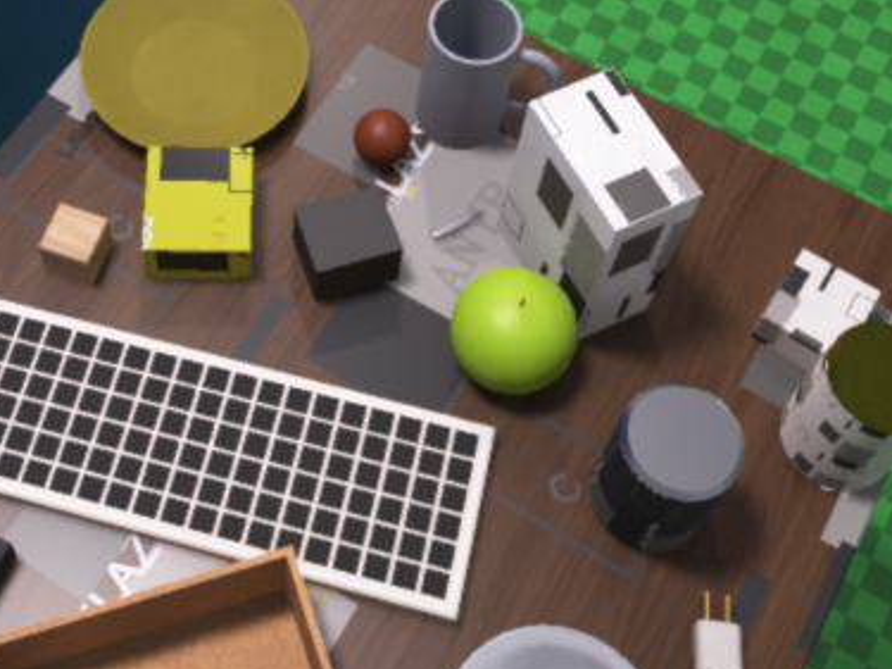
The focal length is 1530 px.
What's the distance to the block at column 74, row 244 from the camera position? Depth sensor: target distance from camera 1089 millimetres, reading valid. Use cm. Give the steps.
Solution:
Distance from the camera = 108.9 cm (given)
Answer: 108.9 cm
